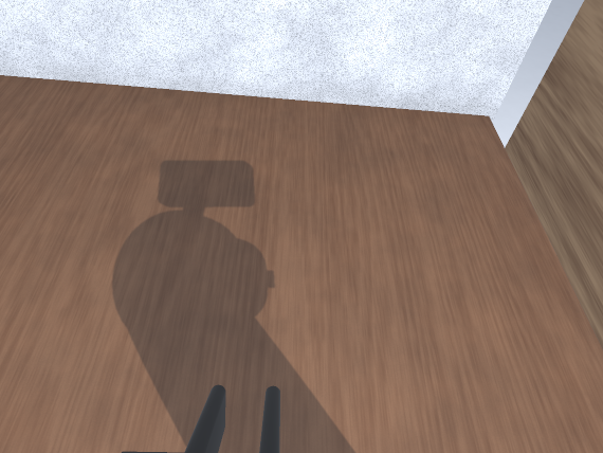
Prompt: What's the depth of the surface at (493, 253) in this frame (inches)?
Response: 17.2 inches.

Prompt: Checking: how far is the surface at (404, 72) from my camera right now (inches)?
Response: 22.3 inches.

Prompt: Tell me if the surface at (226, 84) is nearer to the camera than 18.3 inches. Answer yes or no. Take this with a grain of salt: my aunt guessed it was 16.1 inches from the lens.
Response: No.

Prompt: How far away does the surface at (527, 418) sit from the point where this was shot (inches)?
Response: 12.9 inches.

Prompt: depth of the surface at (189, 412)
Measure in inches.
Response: 12.1 inches.

